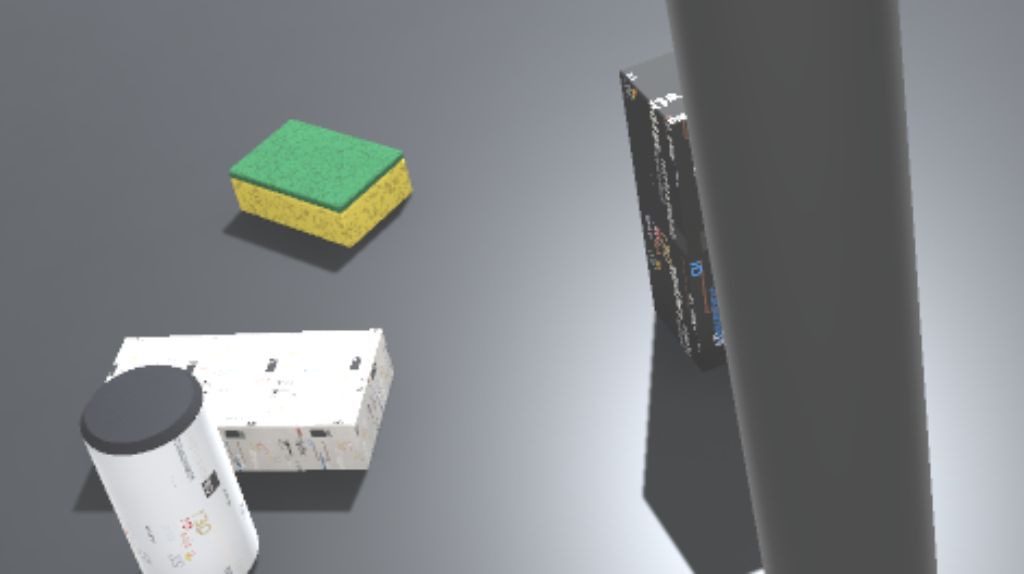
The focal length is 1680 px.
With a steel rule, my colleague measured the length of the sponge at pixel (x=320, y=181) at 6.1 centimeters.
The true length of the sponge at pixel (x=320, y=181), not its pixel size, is 6.1 centimeters.
